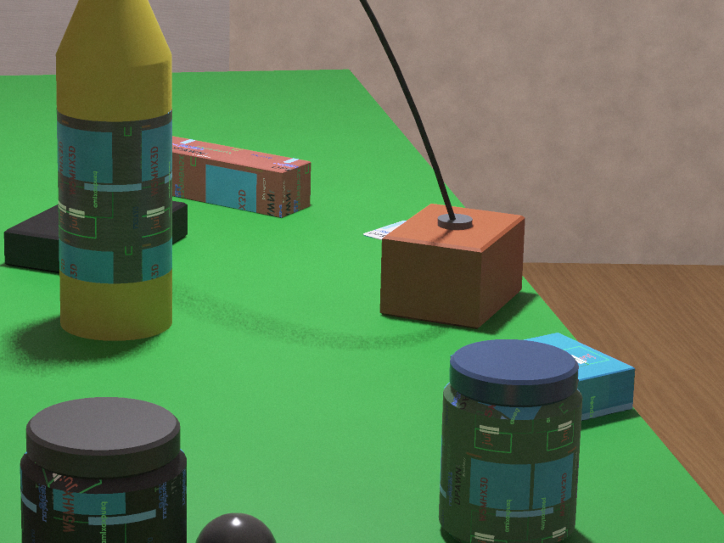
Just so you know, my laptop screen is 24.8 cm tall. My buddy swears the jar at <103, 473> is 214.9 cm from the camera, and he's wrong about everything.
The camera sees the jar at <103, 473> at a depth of 105.9 cm.
